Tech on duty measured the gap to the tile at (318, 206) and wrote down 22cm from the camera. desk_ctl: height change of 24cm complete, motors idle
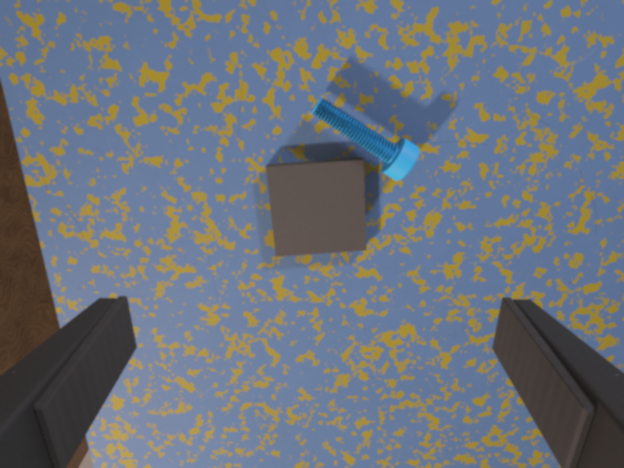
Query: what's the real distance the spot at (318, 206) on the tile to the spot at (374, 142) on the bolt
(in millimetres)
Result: About 42 millimeters.
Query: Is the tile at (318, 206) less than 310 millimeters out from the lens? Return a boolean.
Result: True
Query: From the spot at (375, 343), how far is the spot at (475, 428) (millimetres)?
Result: About 92 millimeters.
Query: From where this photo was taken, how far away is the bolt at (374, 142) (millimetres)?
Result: About 202 millimeters.
